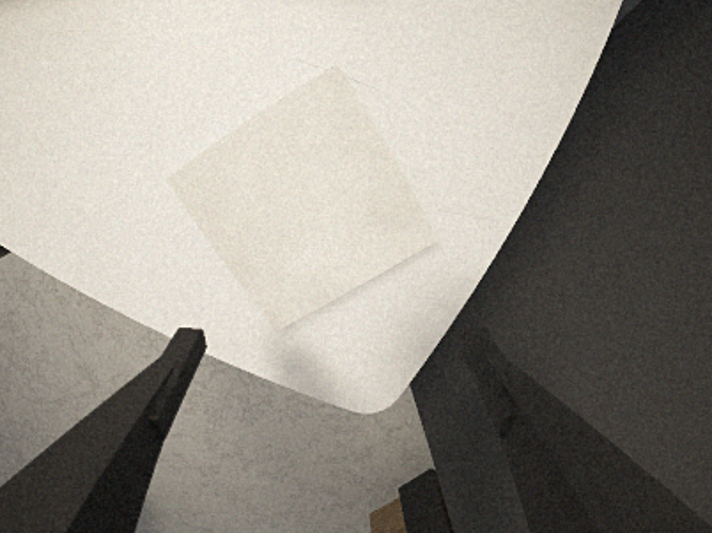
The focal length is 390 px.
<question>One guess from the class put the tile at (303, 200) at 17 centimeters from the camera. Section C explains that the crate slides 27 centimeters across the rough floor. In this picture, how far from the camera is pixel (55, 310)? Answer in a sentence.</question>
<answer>The camera is separated from pixel (55, 310) by 88.3 centimeters.</answer>
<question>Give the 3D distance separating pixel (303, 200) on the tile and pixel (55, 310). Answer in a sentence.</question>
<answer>Between pixel (303, 200) on the tile and pixel (55, 310), the distance is 111.7 centimeters.</answer>
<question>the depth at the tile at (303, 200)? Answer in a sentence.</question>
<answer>The depth of the tile at (303, 200) is 15.6 centimeters.</answer>
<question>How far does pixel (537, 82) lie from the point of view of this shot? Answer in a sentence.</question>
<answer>The camera depth at pixel (537, 82) is 14.9 centimeters.</answer>
